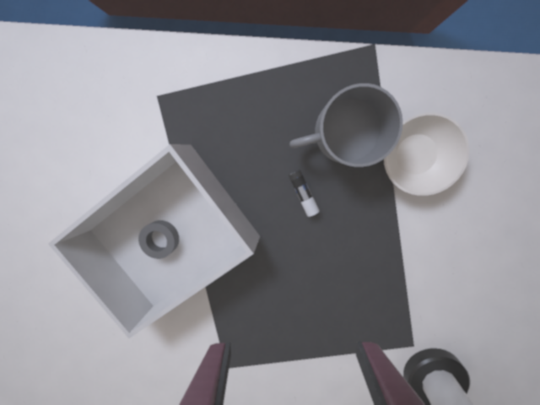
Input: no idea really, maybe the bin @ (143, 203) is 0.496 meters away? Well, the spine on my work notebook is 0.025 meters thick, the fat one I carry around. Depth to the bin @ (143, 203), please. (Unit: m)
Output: 0.433 meters.
